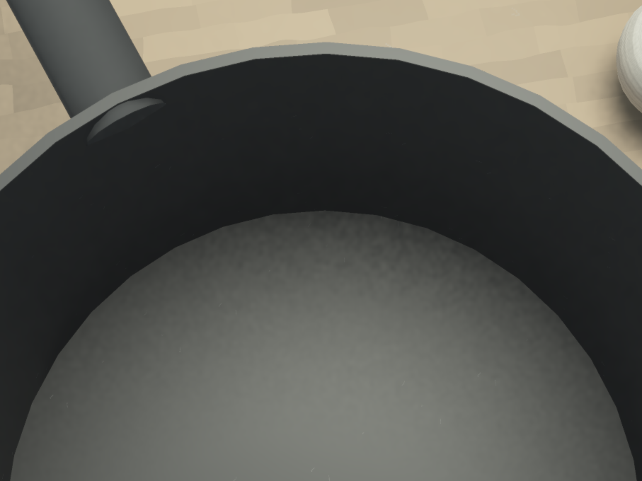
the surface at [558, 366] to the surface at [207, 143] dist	0.131 meters.
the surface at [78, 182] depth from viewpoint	0.327 meters.
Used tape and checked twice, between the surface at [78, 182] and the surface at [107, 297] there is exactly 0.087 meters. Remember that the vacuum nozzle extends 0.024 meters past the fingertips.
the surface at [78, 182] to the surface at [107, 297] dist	0.087 meters.
